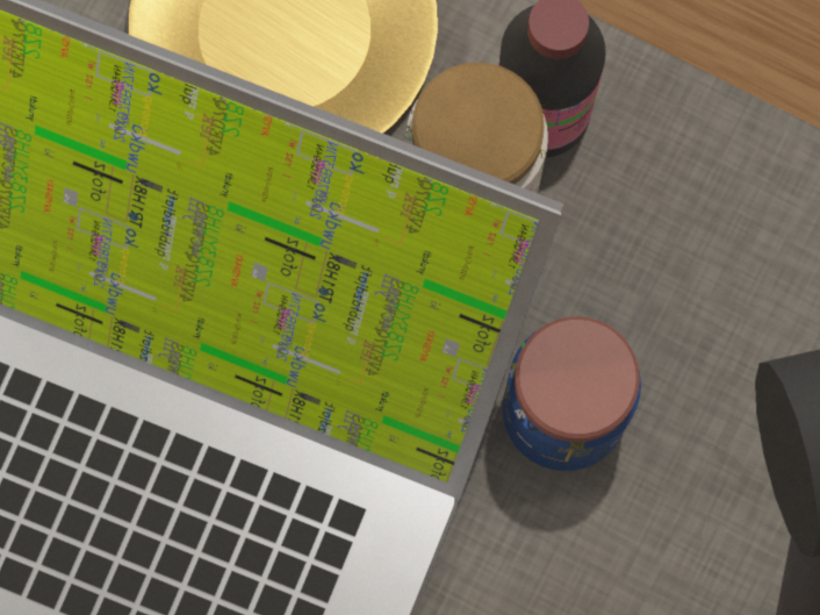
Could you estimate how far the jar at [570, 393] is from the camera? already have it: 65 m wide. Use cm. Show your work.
65 m can't be right, so I'll go by the picture.
Real size ≈ 6.5 cm
Edges: (512, 364), (628, 422)
Apparent size = √((628 − 512)² + (422 − 364)²) = 130 px
Focal length ≈ 2070 px
Distance = focal length × real size ÷ apparent size = 2070 × 6.5 ÷ 130 = 103.5 cm
